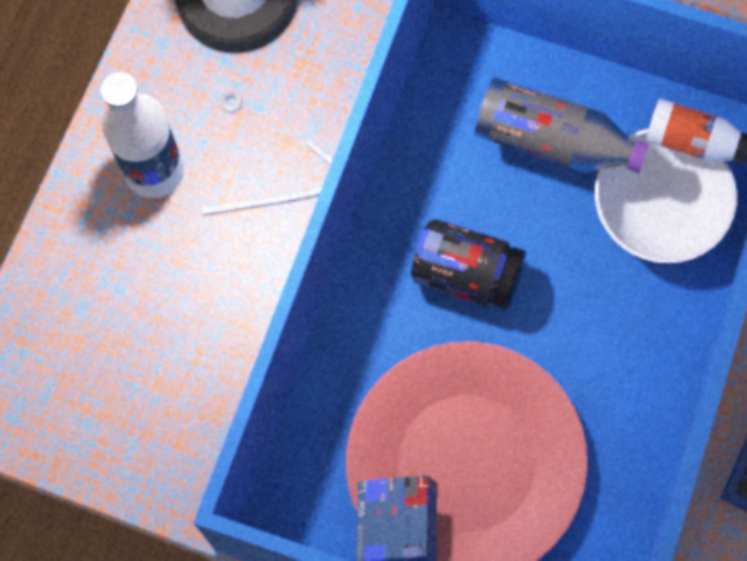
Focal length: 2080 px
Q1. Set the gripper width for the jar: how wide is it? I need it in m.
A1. 0.06

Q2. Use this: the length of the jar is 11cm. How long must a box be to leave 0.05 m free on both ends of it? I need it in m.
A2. 0.21

